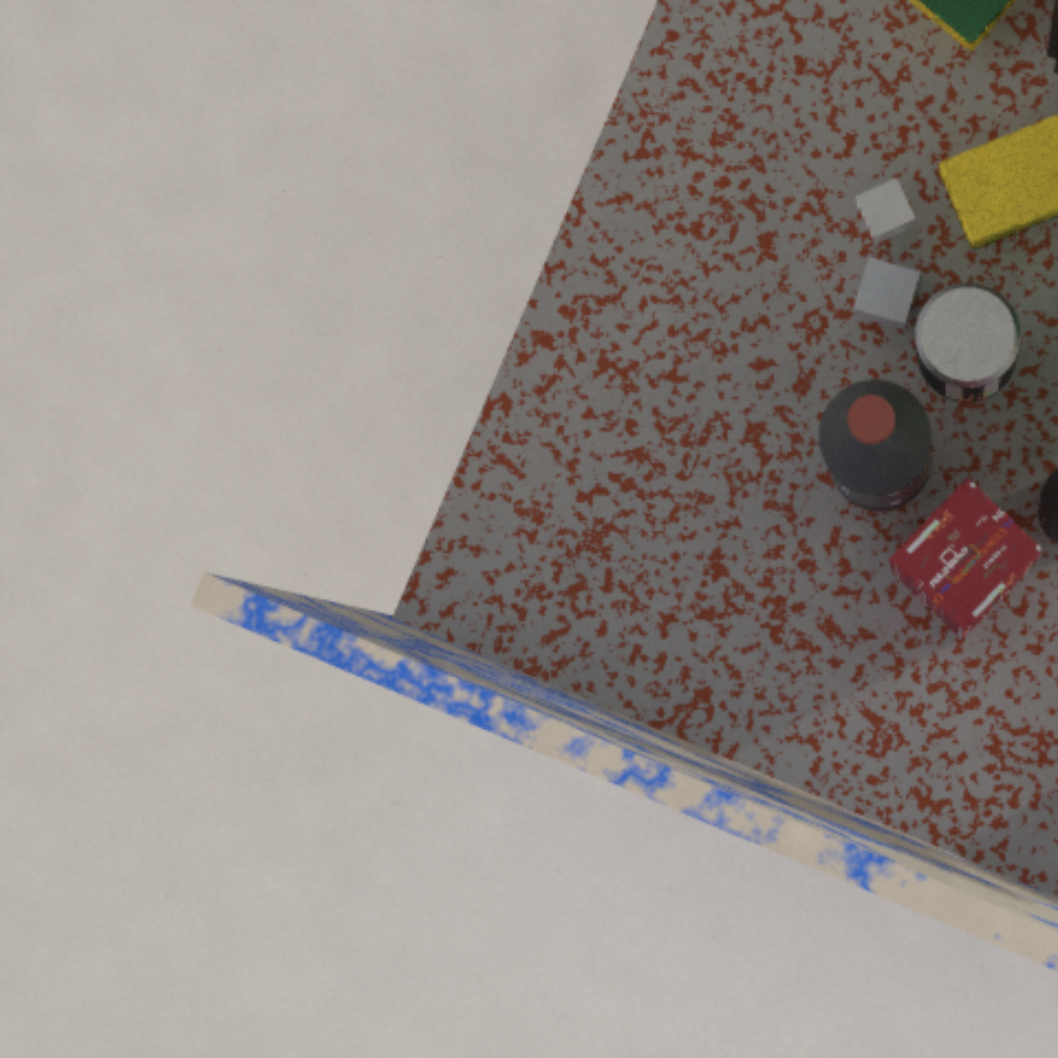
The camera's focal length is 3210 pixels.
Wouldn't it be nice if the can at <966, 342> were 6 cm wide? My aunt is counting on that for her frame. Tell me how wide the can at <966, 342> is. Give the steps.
Distance from the camera ≈ 224.5 cm
Opposite edges: (915, 342), (1019, 342)
Span in the image = 1019 - 915 = 104 px
Real span = distance from the camera × span in the image / focal length = 224.5 × 104 / 3210 = 7.3 cm
